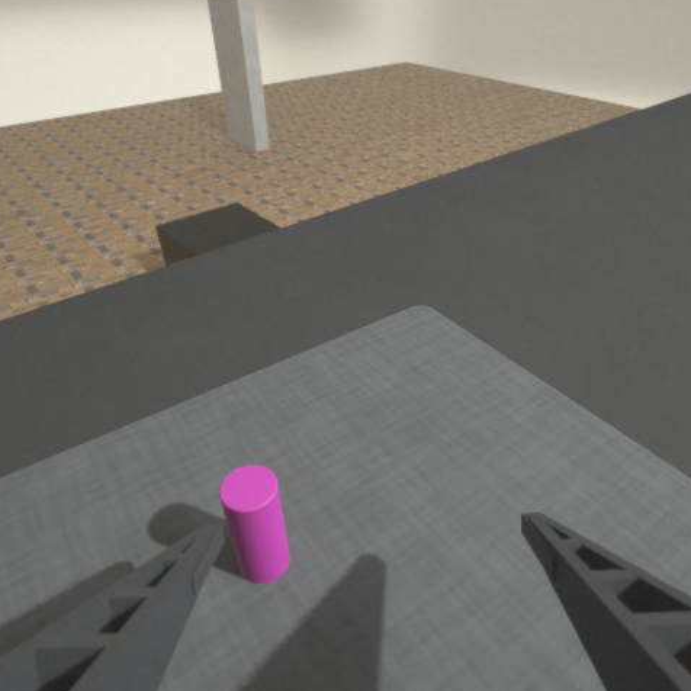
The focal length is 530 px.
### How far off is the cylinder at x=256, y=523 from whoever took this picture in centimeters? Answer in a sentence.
The z-distance from the camera to the cylinder at x=256, y=523 is 16.9 cm.

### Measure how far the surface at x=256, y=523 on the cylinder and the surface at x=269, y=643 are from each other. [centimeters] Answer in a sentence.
Measured point to point, the surface at x=256, y=523 on the cylinder and the surface at x=269, y=643 are 4.3 cm apart.

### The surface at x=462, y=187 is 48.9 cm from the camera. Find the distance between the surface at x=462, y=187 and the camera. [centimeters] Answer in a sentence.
Along the camera's viewing axis, the surface at x=462, y=187 is 48.9 cm out.

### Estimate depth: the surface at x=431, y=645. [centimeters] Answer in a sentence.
The camera sees the surface at x=431, y=645 at a depth of 16.6 cm.

